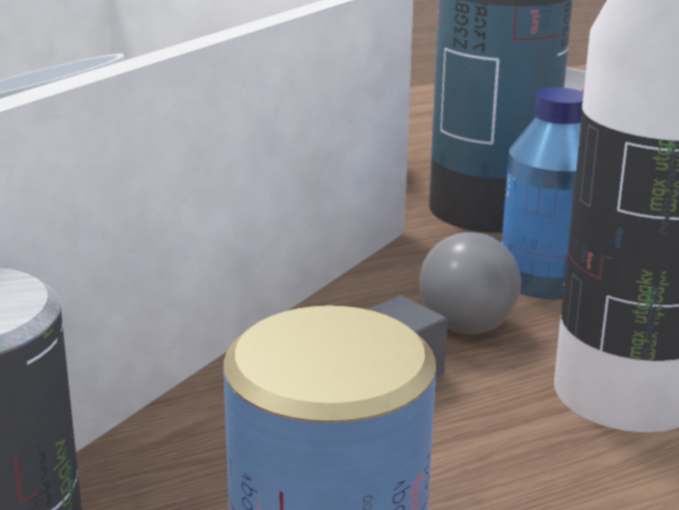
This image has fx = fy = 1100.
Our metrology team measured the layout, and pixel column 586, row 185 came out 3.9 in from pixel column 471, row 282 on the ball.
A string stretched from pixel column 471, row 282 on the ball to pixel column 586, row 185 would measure 3.9 in.
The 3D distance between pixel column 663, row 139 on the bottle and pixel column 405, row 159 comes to 10.2 in.
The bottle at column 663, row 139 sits 17.9 in from the camera.
